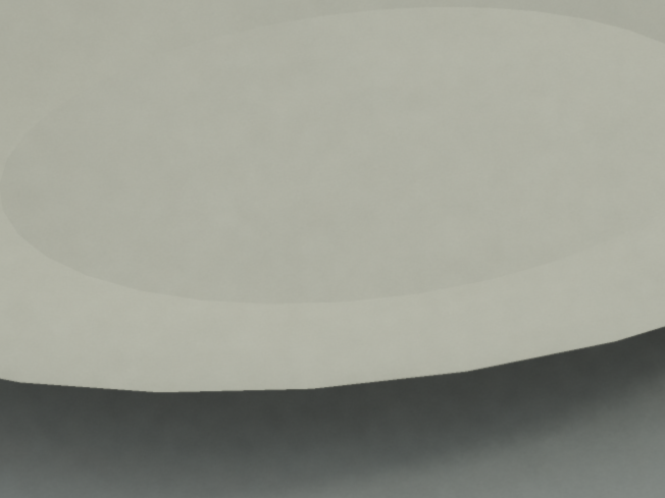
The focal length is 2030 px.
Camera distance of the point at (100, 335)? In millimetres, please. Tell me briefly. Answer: 317 millimetres or so.
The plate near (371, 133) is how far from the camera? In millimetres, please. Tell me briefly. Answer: 401 millimetres or so.
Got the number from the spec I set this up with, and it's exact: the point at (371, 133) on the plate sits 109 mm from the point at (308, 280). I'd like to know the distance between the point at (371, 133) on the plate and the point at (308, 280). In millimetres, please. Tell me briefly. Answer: Using the given value, 109 millimetres.
